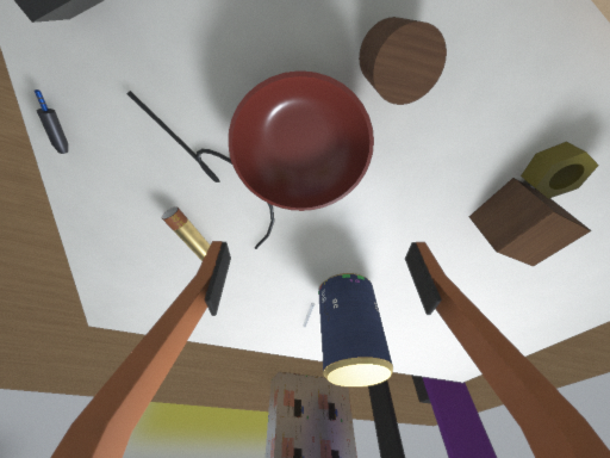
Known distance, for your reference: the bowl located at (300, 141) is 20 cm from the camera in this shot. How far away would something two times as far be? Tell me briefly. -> It works out to 40 cm.
